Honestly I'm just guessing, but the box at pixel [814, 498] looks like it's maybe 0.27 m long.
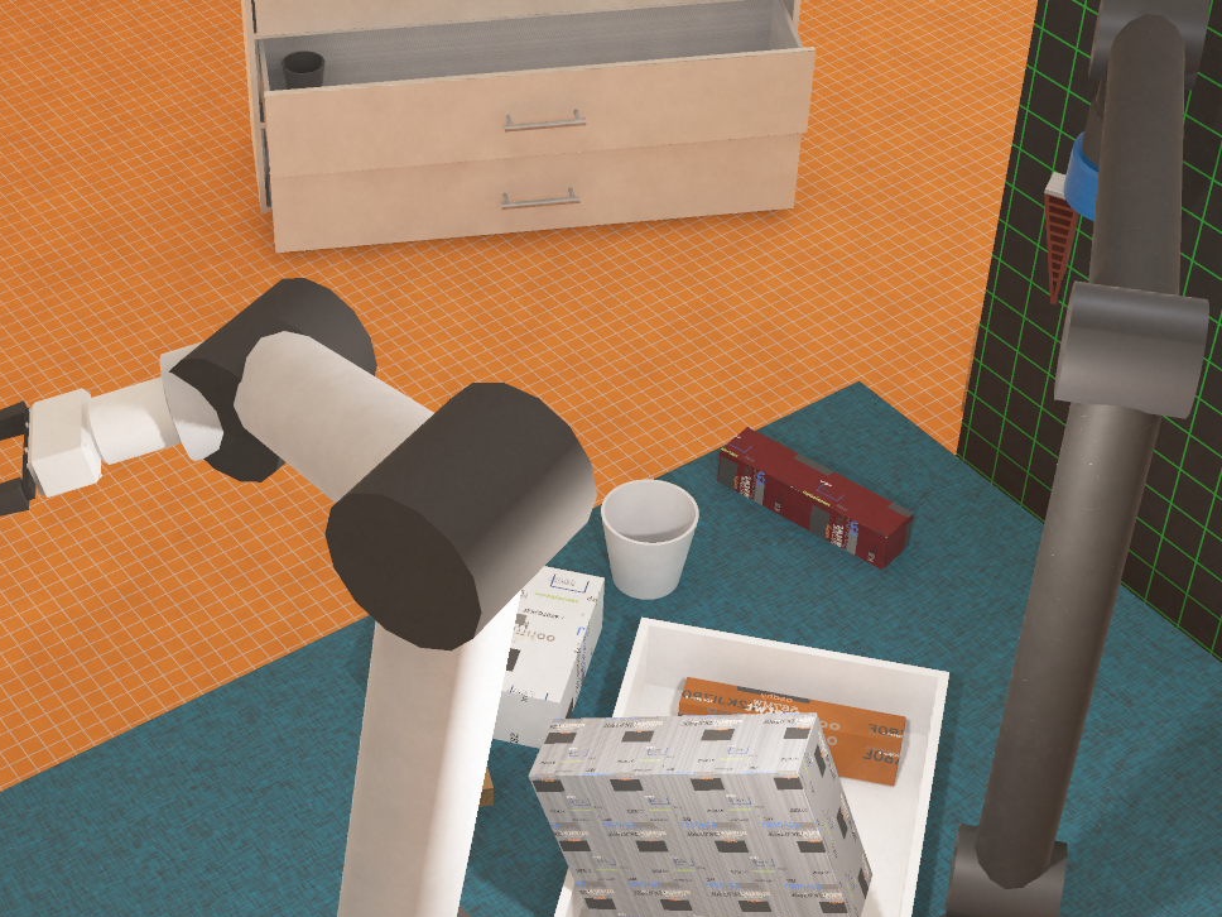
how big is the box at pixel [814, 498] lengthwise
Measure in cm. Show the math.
Distance ≈ 219.9 cm
Opposite edges: (723, 447), (906, 546)
Size in the image = √((906 − 723)² + (546 − 447)²) = 208 px
Focal length ≈ 2380 px
Physical size = distance × size in the image / focal length = 219.9 × 208 / 2380 = 19.2 cm
